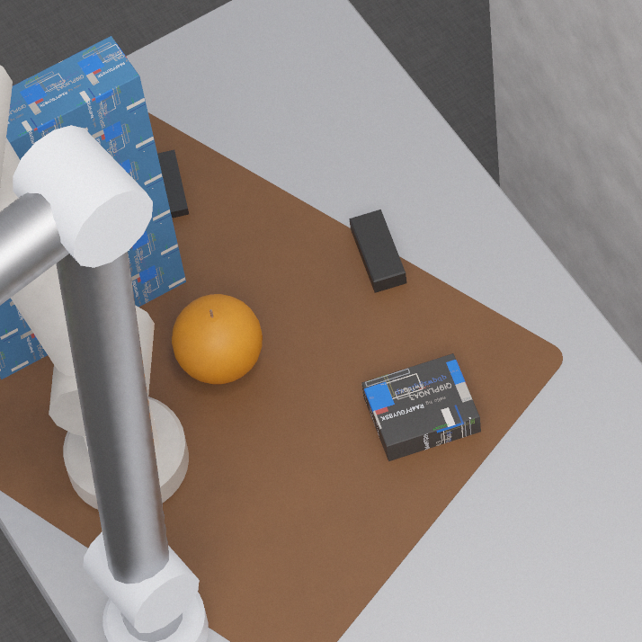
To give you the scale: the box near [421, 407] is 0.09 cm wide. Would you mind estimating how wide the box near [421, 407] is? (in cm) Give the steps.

0.09 cm can't be right, so I'll go by the picture.
Depth ≈ 261.8 cm
Edges: (373, 422), (468, 391)
Size in pixels = √((468 − 373)² + (422 − 391)²) = 100 px
Focal length ≈ 2920 px
Actual size = depth × size in pixels ÷ focal length = 261.8 × 100 ÷ 2920 = 9.0 cm
